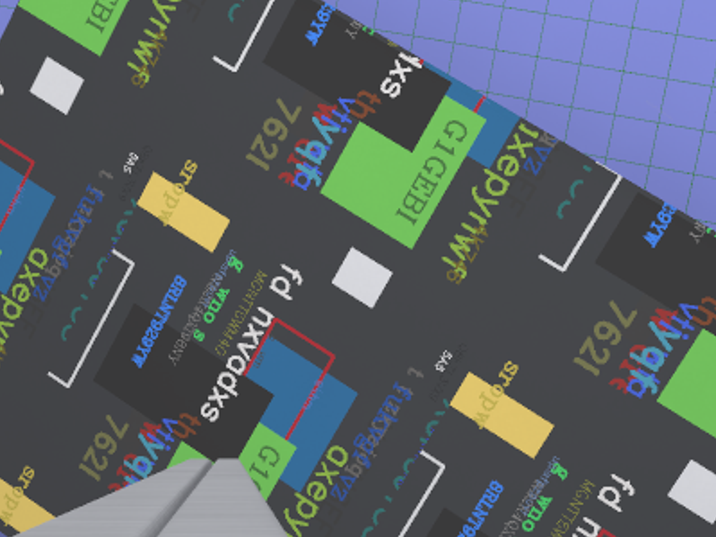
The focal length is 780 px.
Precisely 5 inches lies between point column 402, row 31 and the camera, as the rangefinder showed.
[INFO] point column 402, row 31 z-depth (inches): 5
